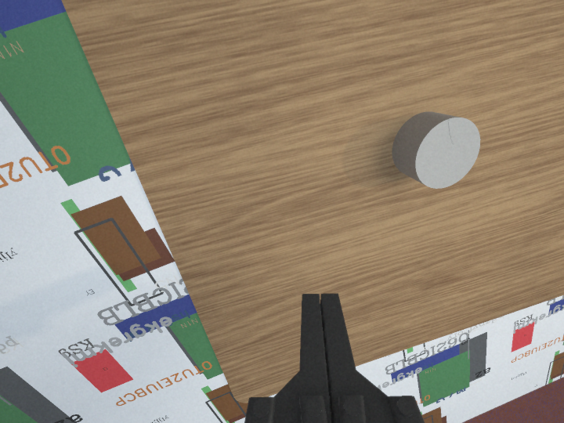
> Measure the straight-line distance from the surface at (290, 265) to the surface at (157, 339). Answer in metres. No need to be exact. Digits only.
0.1
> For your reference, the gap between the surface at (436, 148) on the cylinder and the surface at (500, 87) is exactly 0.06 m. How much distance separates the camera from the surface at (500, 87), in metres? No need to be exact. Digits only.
0.16
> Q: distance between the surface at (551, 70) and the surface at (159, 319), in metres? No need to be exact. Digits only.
0.26
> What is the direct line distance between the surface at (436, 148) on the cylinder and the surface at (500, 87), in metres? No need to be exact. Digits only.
0.06
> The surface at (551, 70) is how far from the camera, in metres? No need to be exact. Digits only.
0.17
